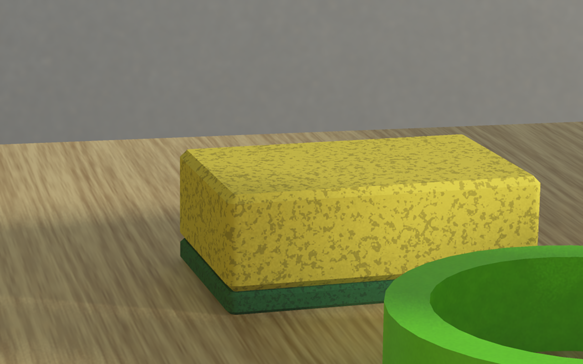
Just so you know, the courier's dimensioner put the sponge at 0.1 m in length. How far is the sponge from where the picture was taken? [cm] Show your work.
True size = 10.0 cm (your figure)
Endpoints: (181, 233), (539, 214)
Apparent size = sqrt((539 - 181)**2 + (233 - 214)**2) = 359 px
Focal length ~ 1930 px
Depth = focal length * true size / apparent size = 1930 * 10.0 / 359 = 53.8 cm
